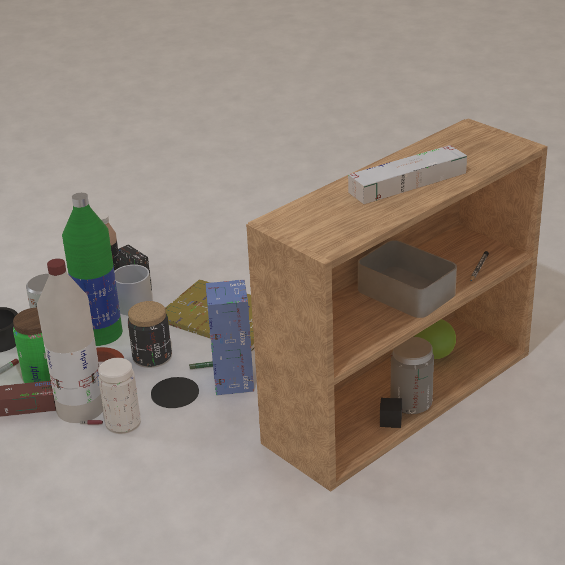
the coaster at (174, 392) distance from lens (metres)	2.1
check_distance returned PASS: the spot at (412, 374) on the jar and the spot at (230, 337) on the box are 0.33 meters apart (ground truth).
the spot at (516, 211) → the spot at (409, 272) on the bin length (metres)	0.22
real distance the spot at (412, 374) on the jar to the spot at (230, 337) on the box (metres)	0.33
